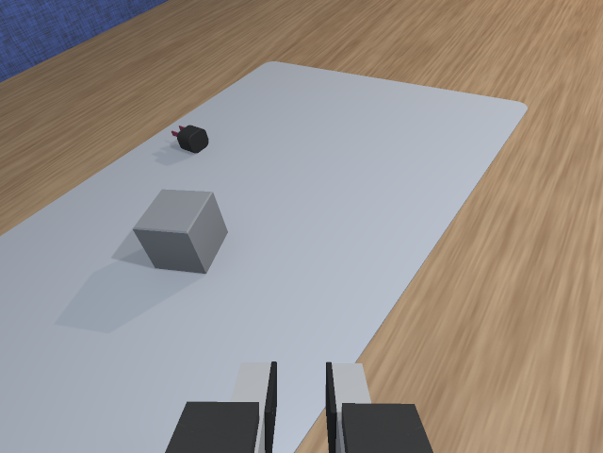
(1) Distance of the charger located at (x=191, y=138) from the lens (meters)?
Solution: 0.514 m
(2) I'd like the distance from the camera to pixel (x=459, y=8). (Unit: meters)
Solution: 0.747 m
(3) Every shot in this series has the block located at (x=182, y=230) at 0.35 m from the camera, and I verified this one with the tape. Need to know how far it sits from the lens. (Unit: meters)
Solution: 0.35 m
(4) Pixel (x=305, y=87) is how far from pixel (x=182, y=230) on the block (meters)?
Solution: 0.355 m
